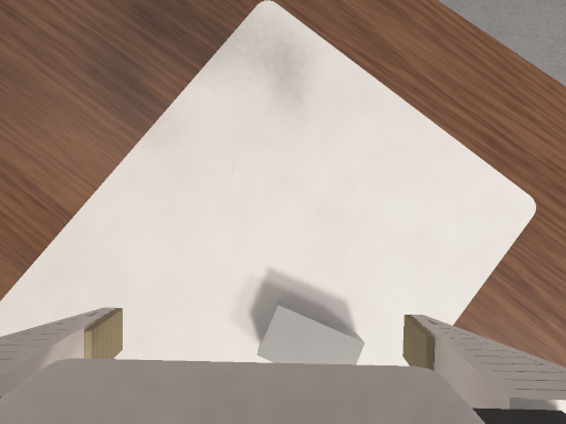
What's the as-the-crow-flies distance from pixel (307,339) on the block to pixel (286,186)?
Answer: 11.7 cm
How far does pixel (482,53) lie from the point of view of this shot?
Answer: 28.6 cm
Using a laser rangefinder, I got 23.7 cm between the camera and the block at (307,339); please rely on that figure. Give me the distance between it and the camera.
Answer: 23.7 cm
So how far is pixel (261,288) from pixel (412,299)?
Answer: 11.9 cm
